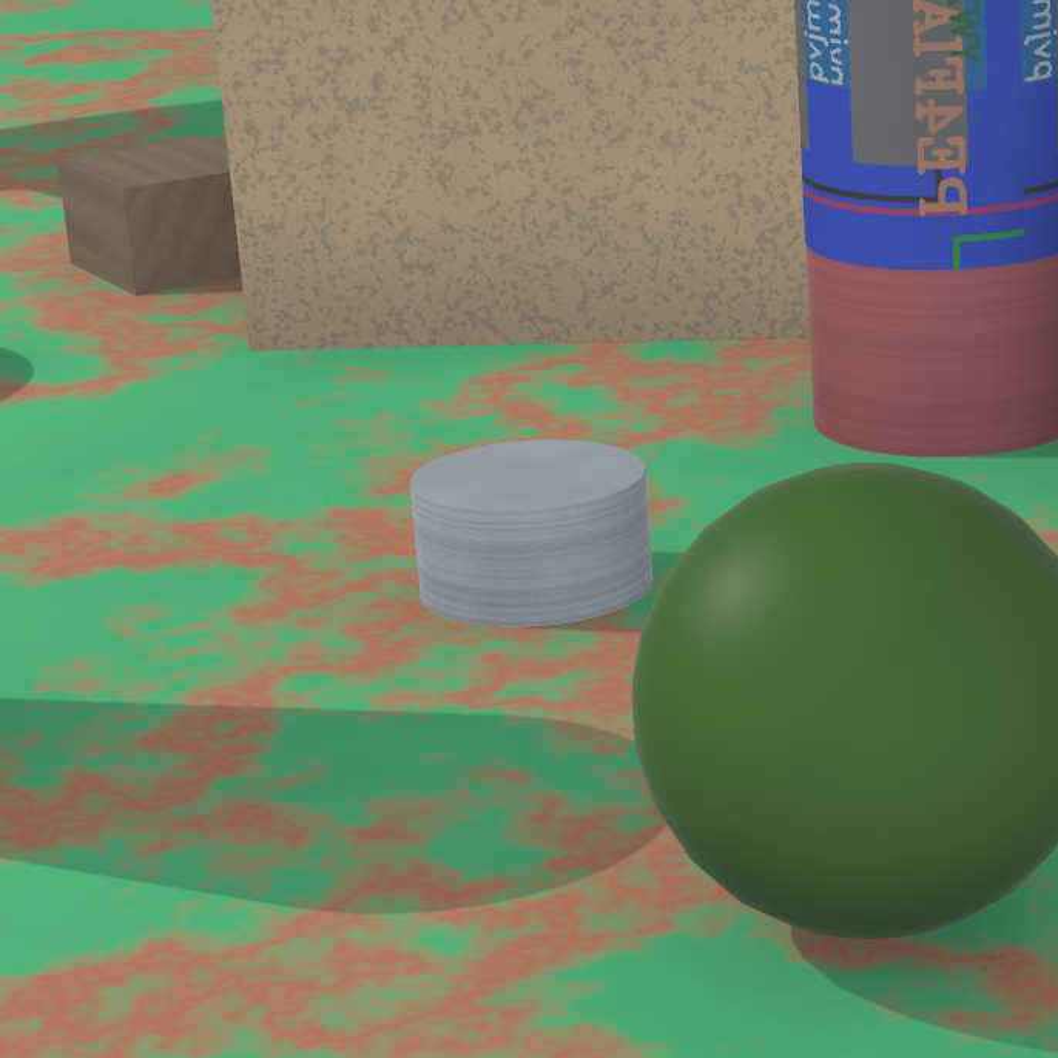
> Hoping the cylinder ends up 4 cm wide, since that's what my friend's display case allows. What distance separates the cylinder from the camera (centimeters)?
57.2
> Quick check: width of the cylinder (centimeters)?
4.2
